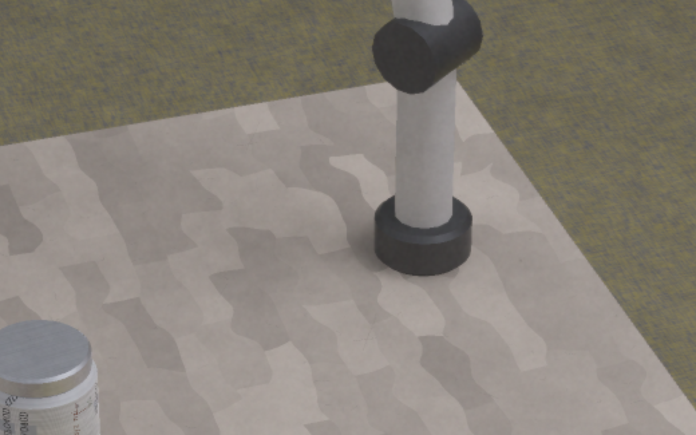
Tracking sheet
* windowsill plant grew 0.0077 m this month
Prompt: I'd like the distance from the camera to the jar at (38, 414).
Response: 2.12 m

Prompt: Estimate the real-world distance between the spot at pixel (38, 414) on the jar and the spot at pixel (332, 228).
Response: 0.43 m

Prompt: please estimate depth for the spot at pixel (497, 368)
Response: 2.34 m

